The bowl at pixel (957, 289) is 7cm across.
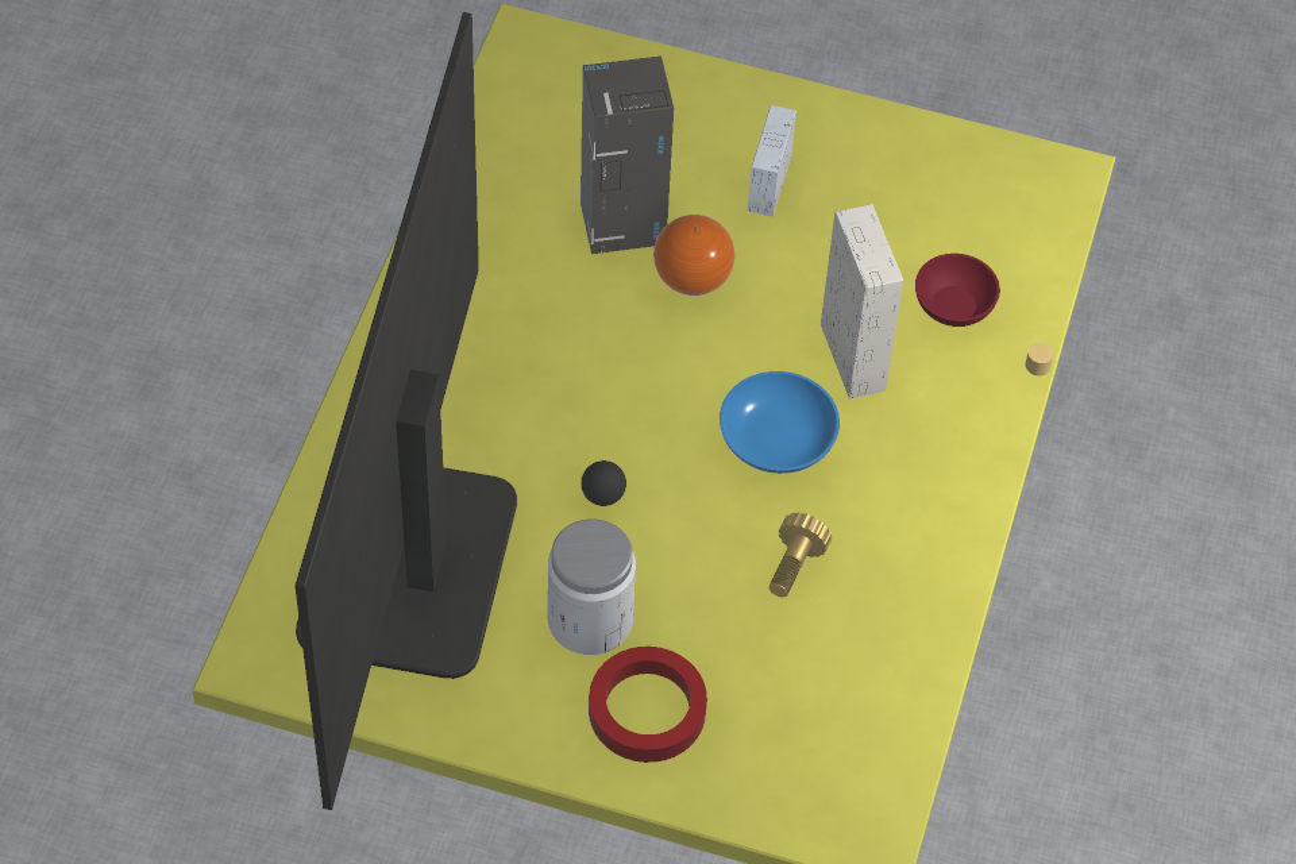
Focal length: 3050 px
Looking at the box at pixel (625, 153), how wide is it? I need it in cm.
7cm
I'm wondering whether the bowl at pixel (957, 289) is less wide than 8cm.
Yes
